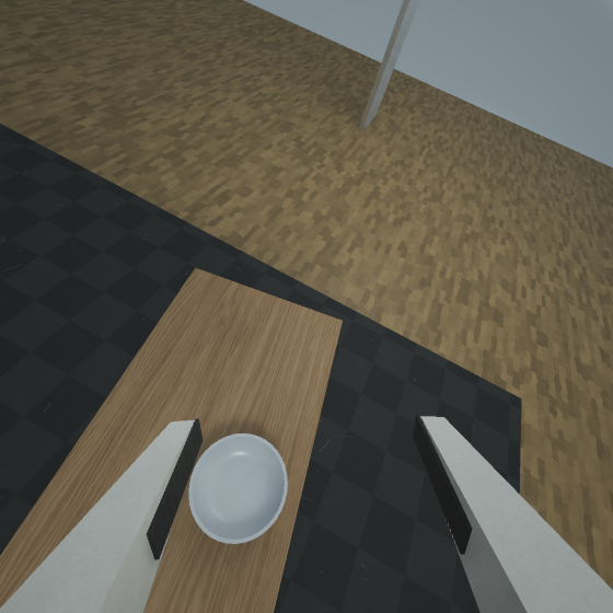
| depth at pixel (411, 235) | 198.4 centimeters. |
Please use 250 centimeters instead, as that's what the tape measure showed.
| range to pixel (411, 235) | 250 centimeters. |
